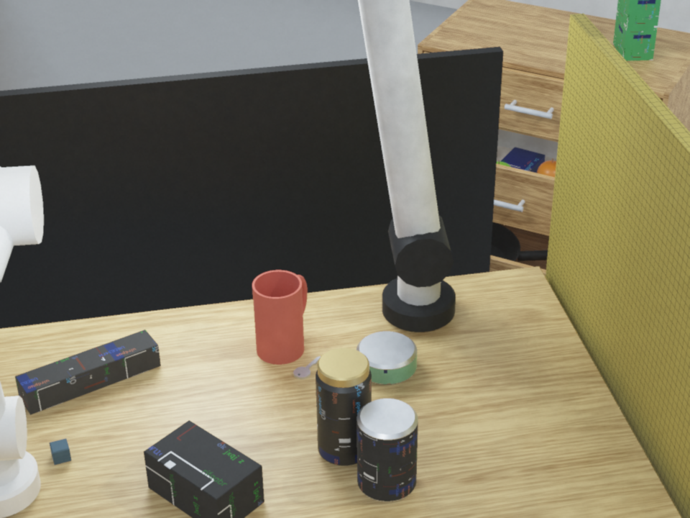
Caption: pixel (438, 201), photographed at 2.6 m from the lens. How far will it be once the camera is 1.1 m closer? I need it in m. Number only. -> 1.5
